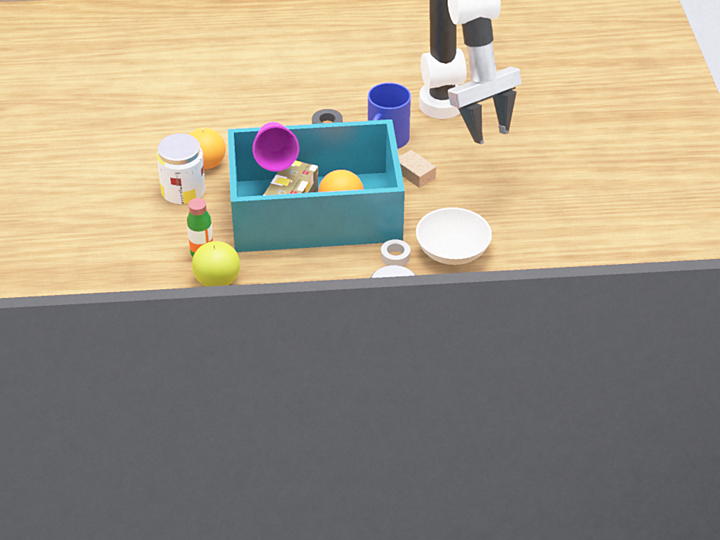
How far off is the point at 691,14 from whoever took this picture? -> about 4.41 m
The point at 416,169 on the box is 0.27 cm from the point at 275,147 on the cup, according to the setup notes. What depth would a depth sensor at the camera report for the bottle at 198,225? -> about 2.49 m
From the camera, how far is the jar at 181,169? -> about 2.59 m
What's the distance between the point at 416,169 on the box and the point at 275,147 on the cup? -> 0.27 cm can't be right. It looks like about 0.27 m.
